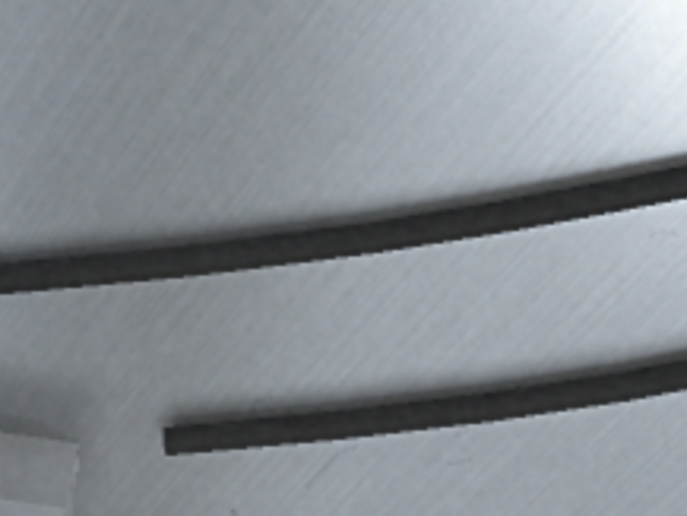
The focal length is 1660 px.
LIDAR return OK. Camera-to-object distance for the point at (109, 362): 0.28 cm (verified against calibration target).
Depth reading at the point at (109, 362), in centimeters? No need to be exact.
It looks closer to 28 cm, so I'd double-check that 0.28 cm.
